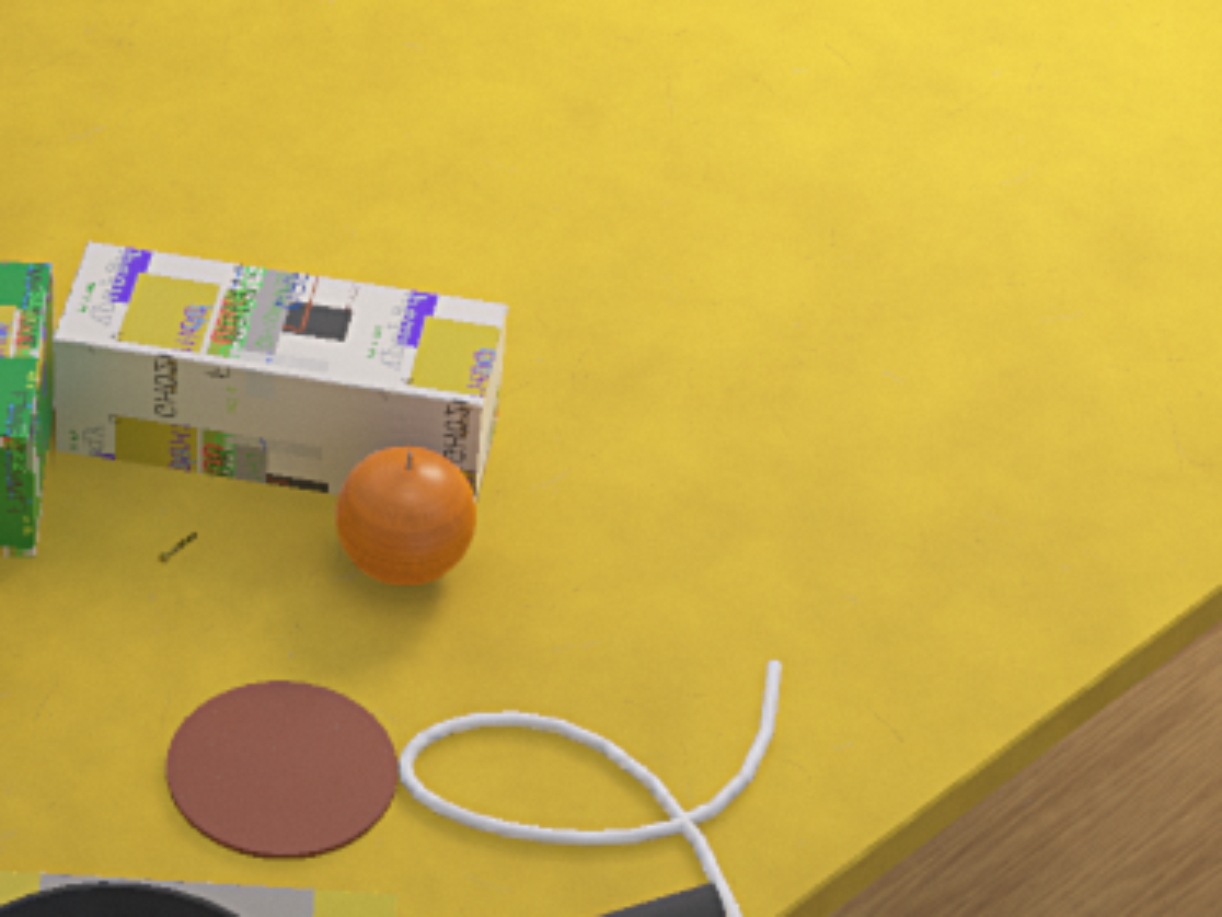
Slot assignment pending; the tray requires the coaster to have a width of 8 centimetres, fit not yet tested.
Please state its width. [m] 0.1 m.
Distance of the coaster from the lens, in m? 1.77 m.
